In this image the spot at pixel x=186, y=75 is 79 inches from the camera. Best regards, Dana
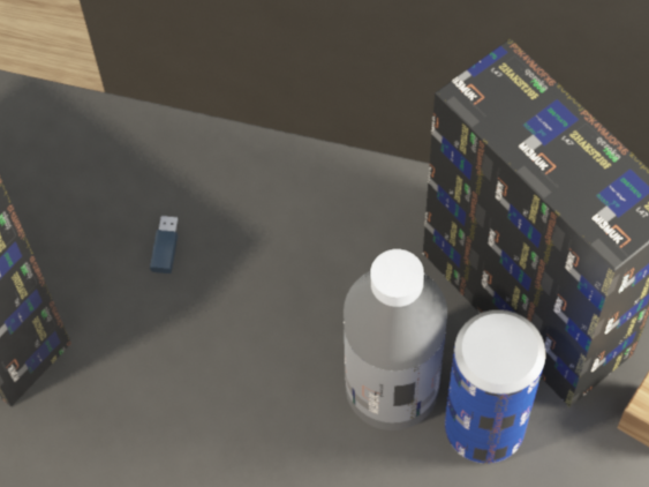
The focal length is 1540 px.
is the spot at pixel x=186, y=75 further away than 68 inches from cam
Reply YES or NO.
YES
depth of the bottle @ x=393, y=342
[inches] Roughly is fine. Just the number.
43
